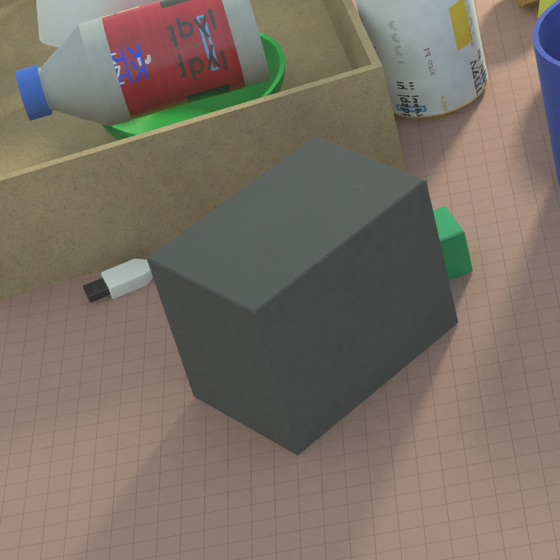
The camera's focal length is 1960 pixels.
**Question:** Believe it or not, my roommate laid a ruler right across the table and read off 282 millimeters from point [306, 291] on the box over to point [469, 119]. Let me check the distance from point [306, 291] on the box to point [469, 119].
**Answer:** 282 millimeters

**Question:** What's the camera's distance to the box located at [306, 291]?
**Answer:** 957 millimeters

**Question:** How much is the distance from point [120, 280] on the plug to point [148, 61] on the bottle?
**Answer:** 137 millimeters

